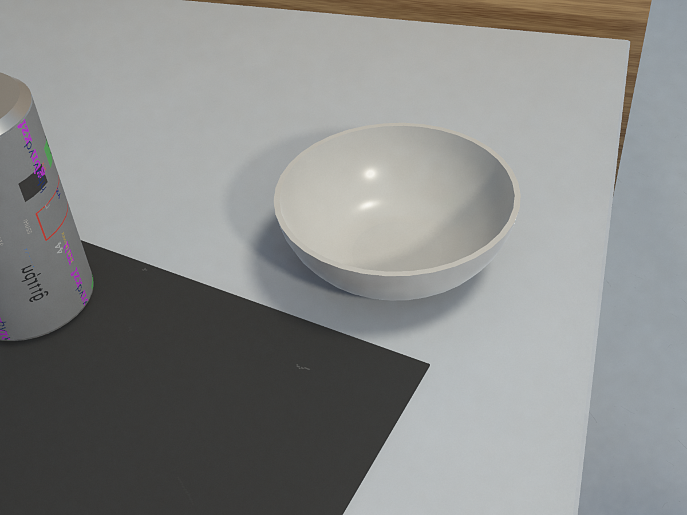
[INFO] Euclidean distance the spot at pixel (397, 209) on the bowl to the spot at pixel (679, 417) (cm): 100.9
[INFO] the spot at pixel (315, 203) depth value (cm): 48.8
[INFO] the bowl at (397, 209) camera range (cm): 50.3
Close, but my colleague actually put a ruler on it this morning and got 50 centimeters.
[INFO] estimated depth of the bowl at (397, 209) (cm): 50
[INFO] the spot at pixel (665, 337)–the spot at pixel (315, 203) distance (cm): 112.8
